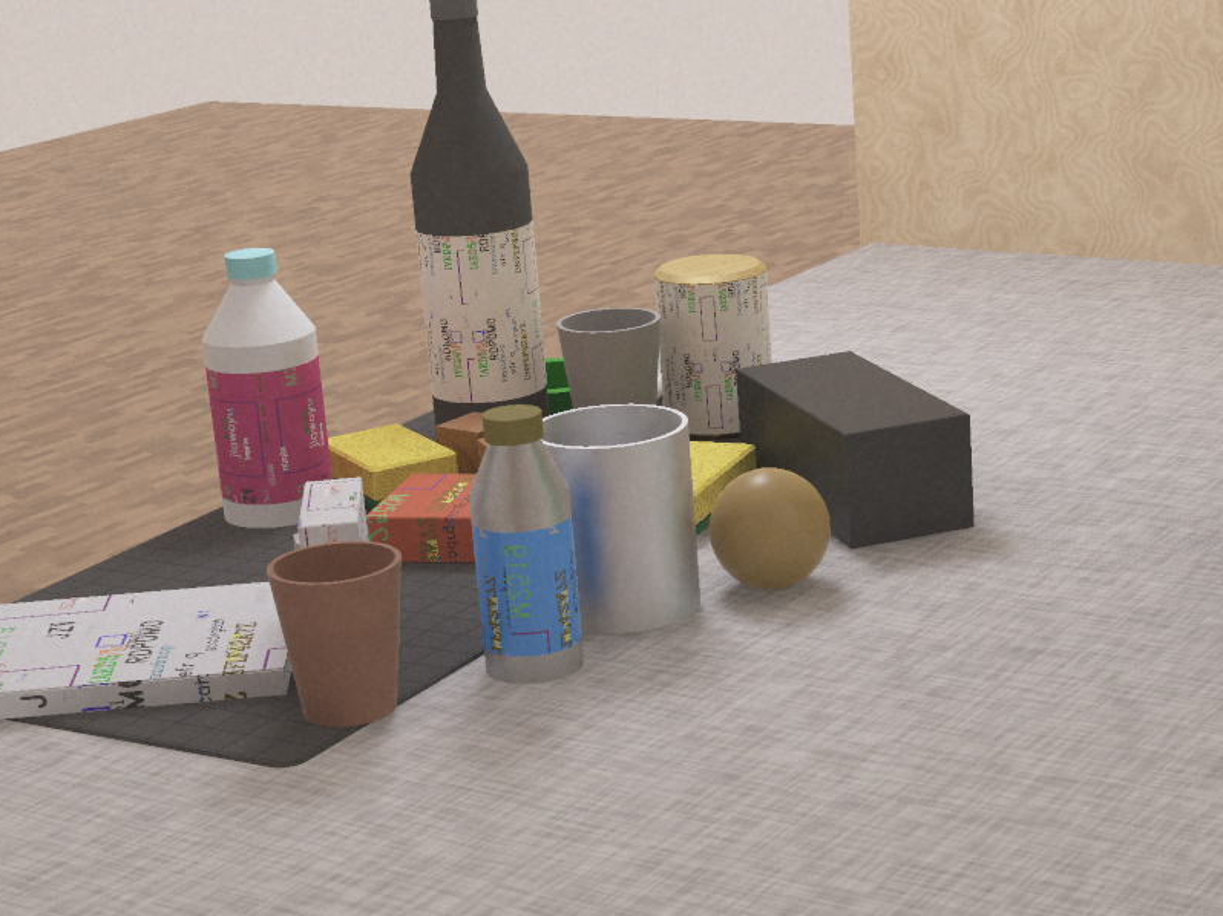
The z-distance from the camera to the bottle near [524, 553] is 4.4ft.
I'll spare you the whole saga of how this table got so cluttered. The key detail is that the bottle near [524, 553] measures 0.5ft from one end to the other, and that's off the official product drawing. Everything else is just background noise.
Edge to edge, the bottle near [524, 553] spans 0.2ft.
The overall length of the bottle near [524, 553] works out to 0.5ft.
